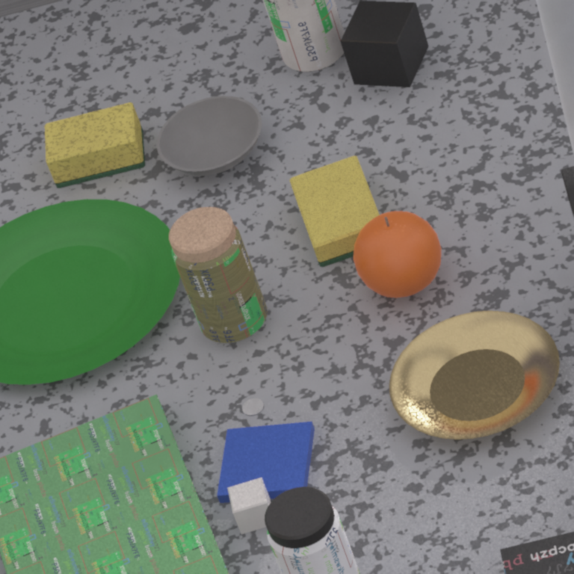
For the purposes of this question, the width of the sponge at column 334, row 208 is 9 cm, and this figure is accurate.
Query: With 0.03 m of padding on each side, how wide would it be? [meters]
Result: 0.15
